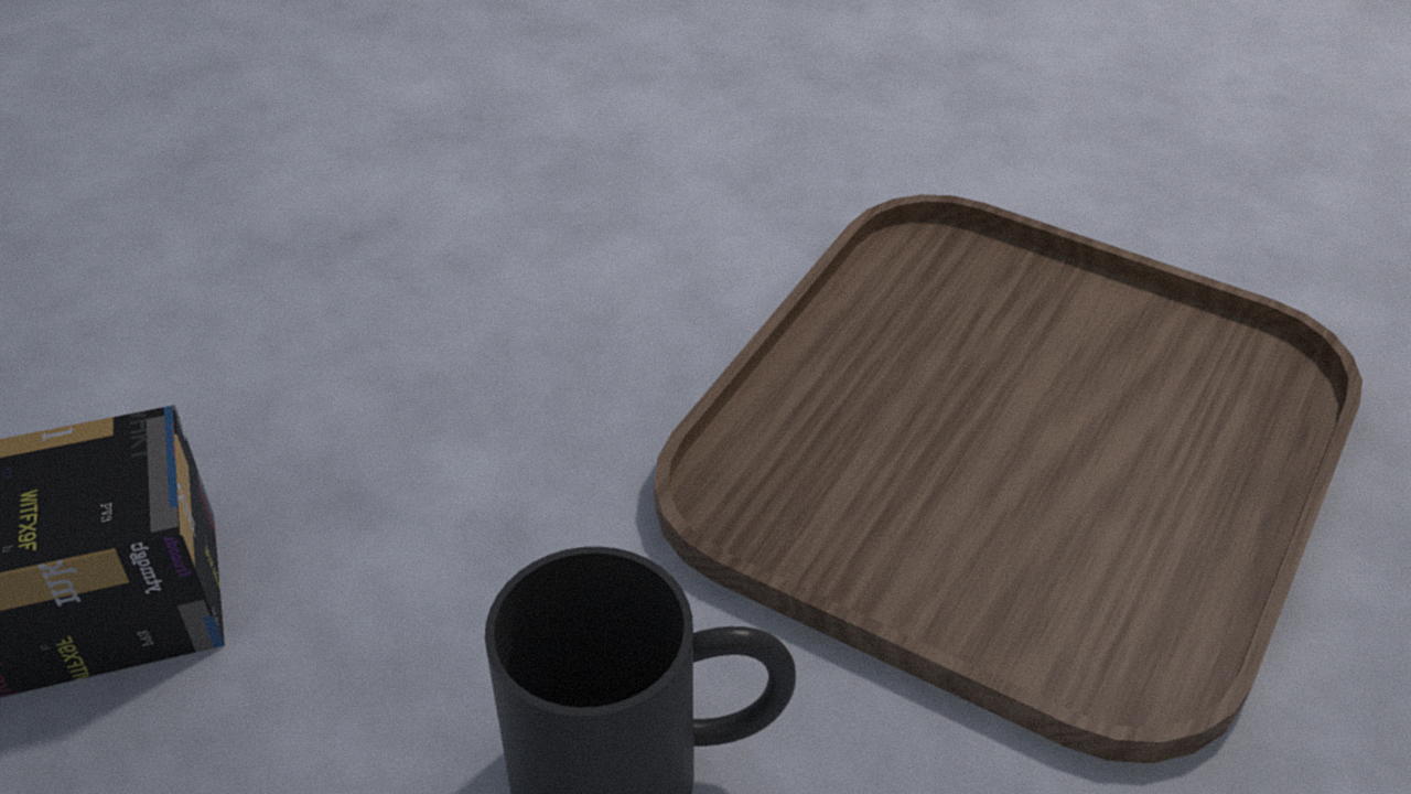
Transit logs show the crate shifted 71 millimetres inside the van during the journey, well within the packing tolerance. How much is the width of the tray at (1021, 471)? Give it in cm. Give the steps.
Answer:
Distance from the camera ≈ 63.7 cm
Edges: (735, 357), (1296, 571)
Span in pixels = √((1296 − 735)² + (571 − 357)²) = 600 px
Focal length ≈ 1450 px
True span = distance from the camera × span in pixels / focal length = 63.7 × 600 / 1450 = 26.4 cm
